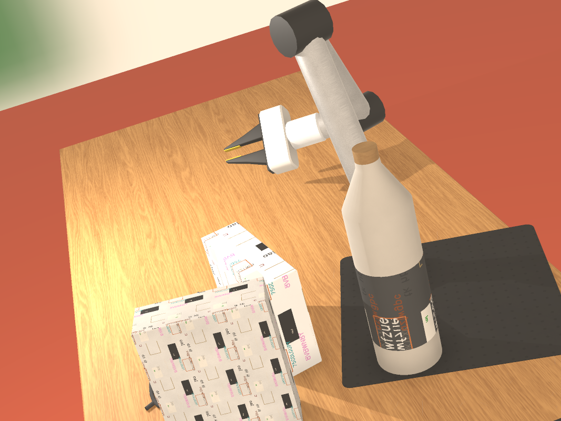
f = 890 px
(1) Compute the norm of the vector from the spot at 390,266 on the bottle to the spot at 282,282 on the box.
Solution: about 153 millimetres
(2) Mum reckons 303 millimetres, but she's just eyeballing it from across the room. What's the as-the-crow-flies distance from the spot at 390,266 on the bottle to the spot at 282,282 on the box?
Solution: about 153 millimetres
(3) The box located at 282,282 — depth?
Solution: about 1149 millimetres
